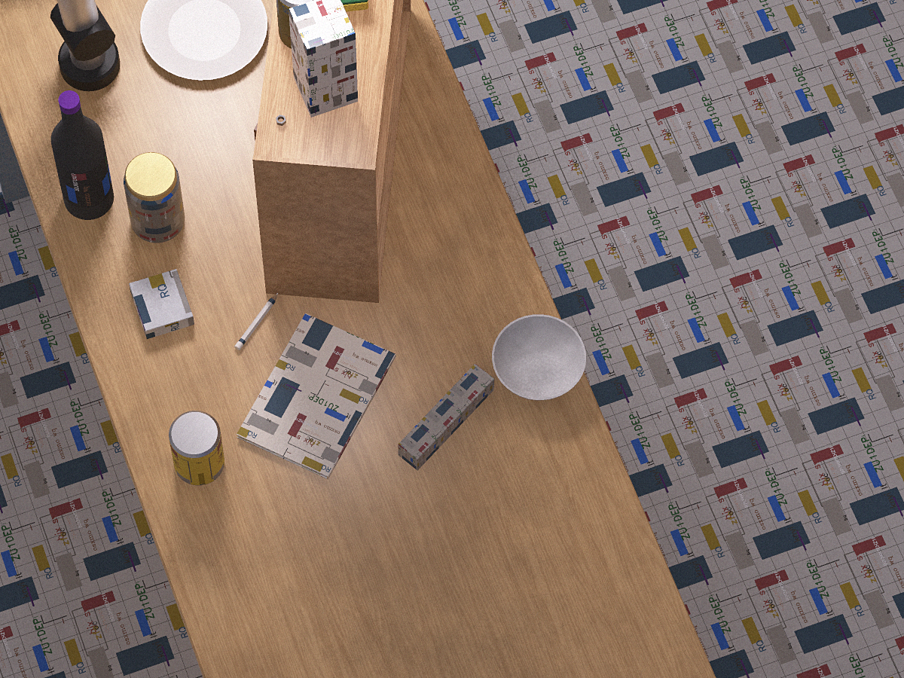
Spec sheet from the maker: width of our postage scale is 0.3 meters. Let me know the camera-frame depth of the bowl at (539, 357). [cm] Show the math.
Real size ~ 13.7 cm
Edge pixels: (492, 357), (585, 357)
Size in pixels = 585 - 492 = 93 px
Focal length ~ 3150 px
Distance = focal length * real size / size in pixels = 3150 * 13.7 / 93 = 464.0 cm
